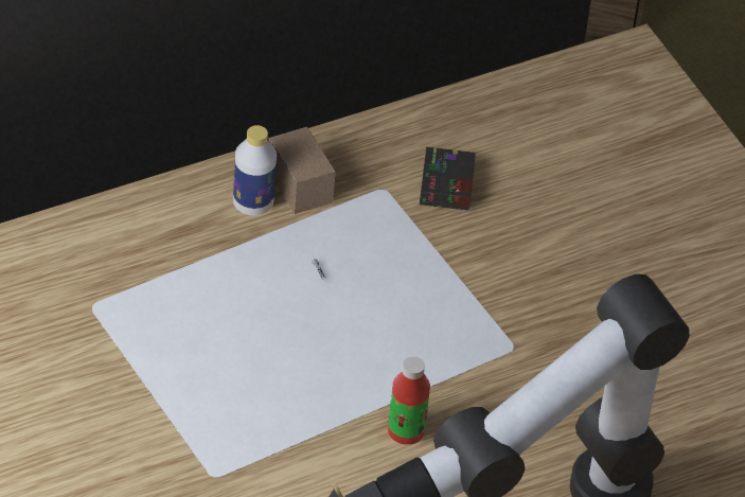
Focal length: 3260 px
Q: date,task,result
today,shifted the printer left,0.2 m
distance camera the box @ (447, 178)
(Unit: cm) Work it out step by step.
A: Physical span ≈ 7.2 cm
Edges: (423, 175), (472, 181)
Span in pixels = √((472 − 423)² + (181 − 175)²) = 49 px
Distance from the camera = focal length × physical span ÷ span in pixels = 3260 × 7.2 ÷ 49 = 479.0 cm
